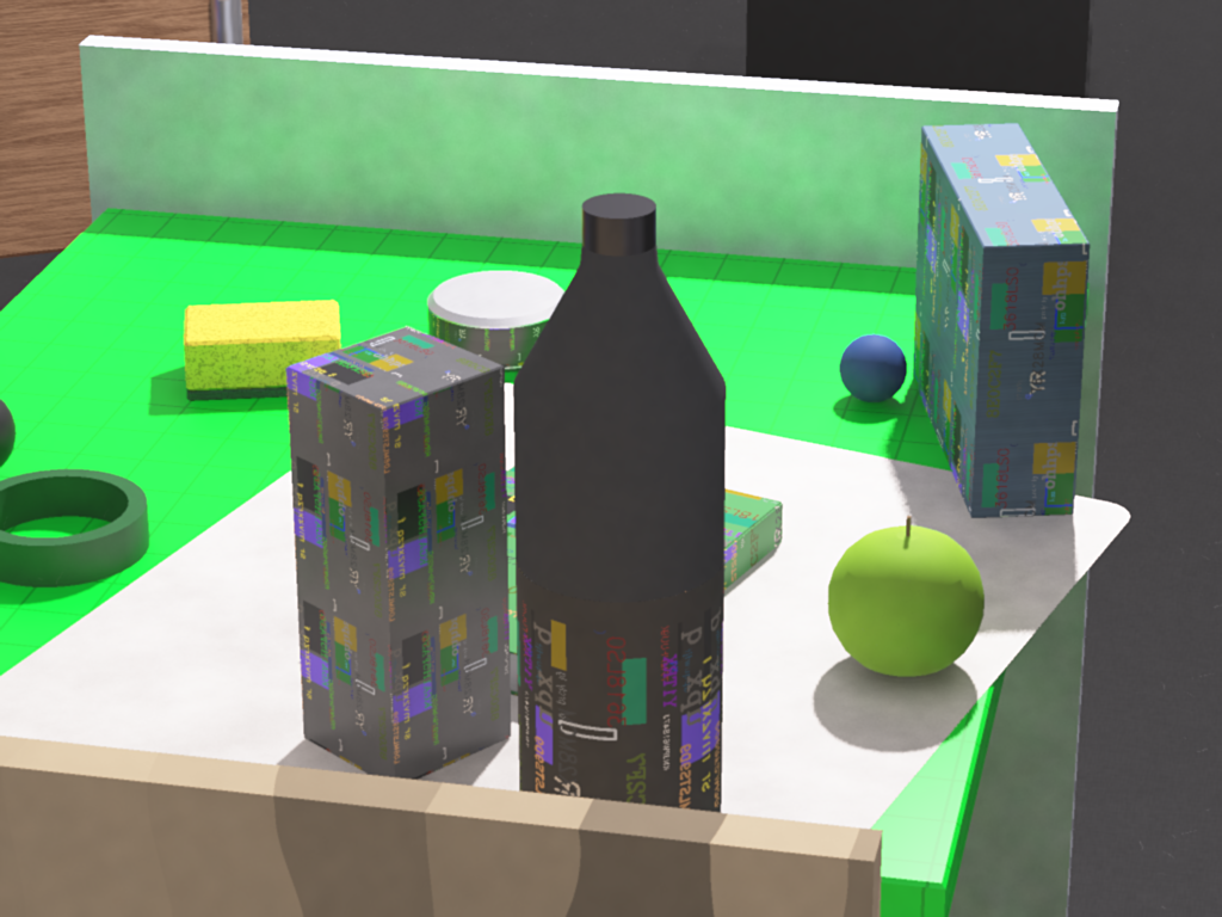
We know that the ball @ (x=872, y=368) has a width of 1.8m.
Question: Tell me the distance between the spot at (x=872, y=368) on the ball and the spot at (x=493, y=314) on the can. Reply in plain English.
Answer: It comes to 0.23m.

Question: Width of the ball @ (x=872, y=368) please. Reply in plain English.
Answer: I think there's been a mix-up: it looks like 0.04m, not 1.8m.

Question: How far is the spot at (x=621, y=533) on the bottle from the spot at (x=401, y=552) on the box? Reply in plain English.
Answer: approx 0.17m

